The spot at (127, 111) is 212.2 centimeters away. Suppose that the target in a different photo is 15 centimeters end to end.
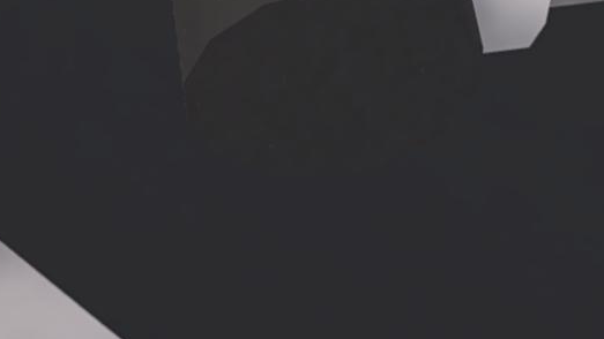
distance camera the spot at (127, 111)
212.2 centimeters
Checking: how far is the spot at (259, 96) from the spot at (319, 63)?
2.3 centimeters
